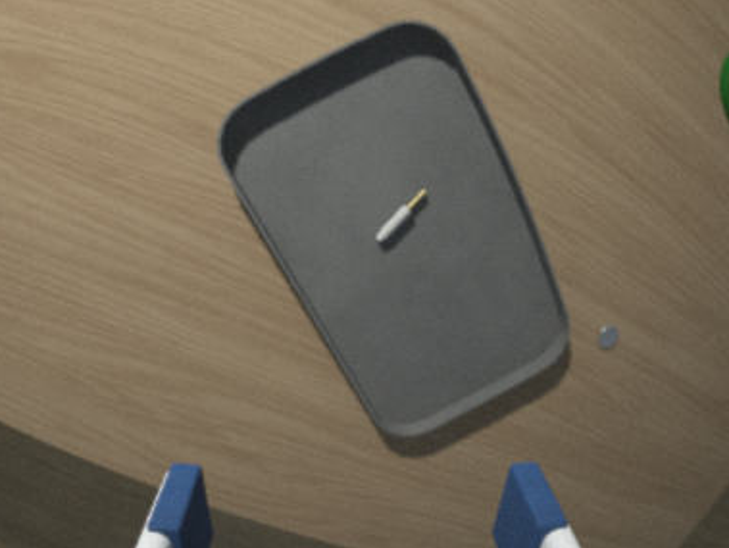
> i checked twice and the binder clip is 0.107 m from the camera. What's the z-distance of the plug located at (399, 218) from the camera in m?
0.355 m
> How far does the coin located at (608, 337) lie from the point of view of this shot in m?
0.418 m
